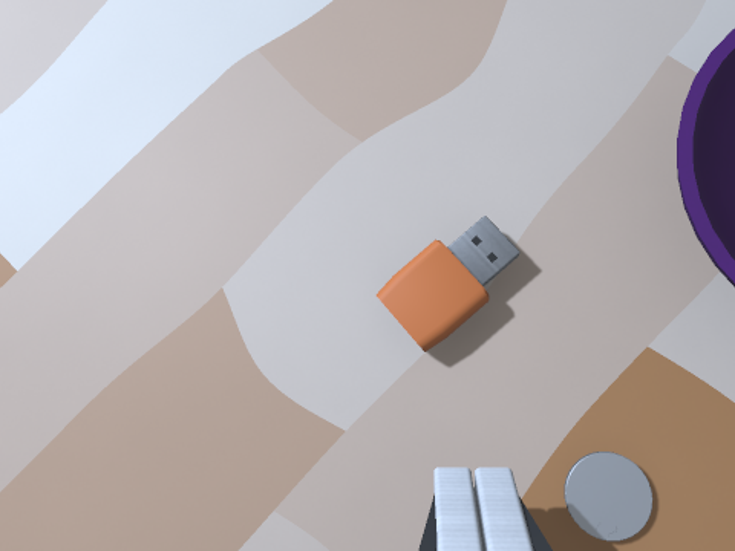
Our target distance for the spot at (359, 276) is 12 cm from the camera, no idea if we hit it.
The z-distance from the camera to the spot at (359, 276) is 13.6 cm.
